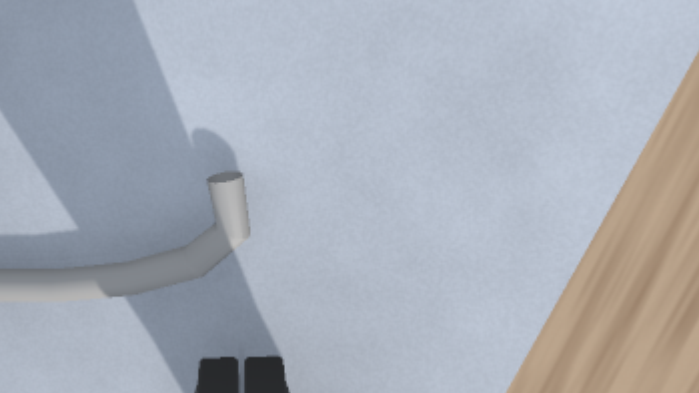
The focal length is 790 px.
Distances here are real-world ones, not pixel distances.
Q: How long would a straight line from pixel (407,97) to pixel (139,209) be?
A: 5.6 cm
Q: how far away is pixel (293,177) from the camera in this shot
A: 14.6 cm
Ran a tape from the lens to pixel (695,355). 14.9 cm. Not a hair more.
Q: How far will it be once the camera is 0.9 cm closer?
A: 14 cm
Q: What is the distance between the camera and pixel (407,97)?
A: 13.9 cm
